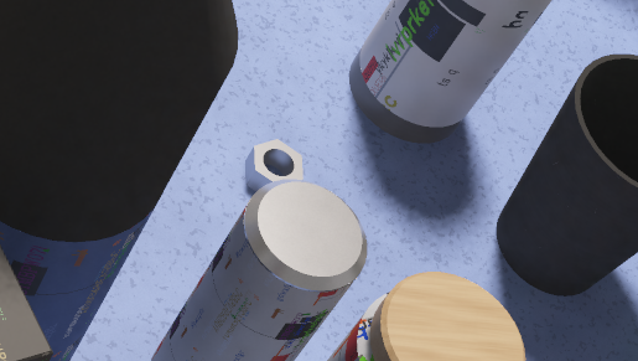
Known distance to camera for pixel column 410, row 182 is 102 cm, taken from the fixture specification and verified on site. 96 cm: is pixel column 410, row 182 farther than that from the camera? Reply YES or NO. YES
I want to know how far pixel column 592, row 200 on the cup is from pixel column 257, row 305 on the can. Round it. roughly 24 cm
